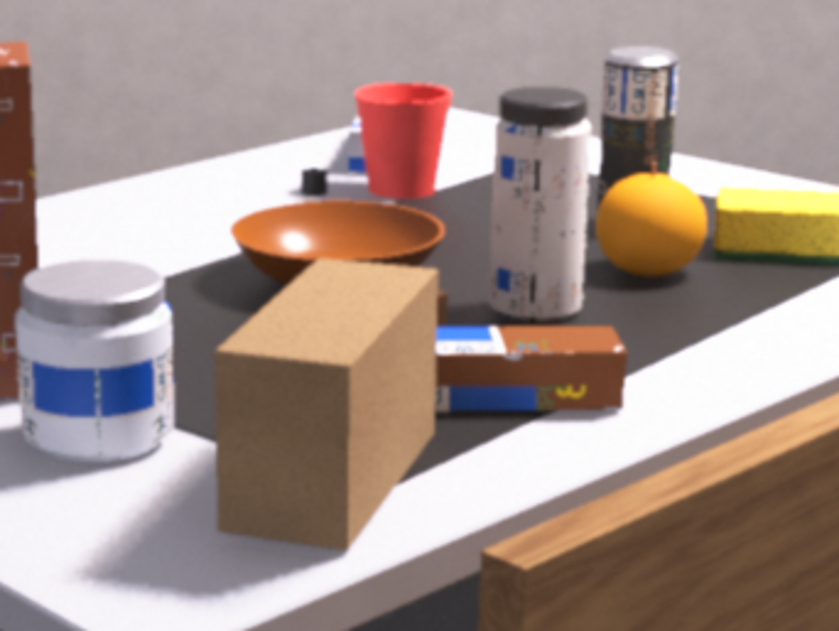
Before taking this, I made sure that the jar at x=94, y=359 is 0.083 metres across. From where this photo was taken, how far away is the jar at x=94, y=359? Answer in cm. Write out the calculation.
Actual size ≈ 8.3 cm (given)
Edge pixels: (19, 361), (171, 357)
Apparent size = √((171 - 19)² + (361 - 357)²) = 152 px
Focal length ≈ 1970 px
Distance from the camera = focal length × actual size / apparent size = 1970 × 8.3 / 152 = 107.6 cm
